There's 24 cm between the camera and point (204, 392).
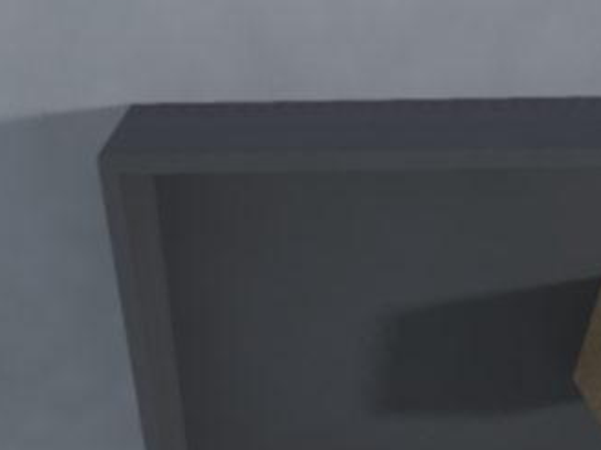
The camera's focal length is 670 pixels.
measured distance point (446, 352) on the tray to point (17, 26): 16.8 cm
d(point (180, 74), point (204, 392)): 11.3 cm
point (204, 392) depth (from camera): 24 cm
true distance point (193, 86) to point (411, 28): 6.3 cm
